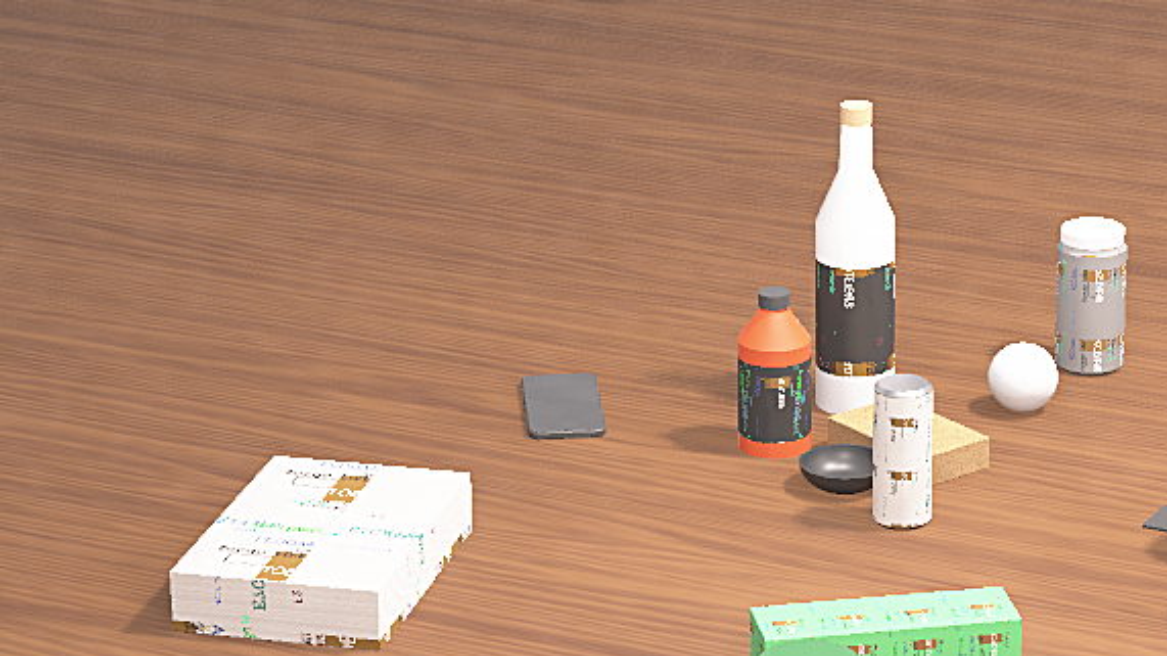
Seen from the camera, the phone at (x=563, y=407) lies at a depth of 4.11 metres.
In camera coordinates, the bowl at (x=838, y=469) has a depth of 3.96 metres.
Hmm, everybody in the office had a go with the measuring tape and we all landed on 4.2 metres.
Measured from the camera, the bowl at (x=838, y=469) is 4.2 metres away.
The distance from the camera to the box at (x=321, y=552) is 3.89 metres.
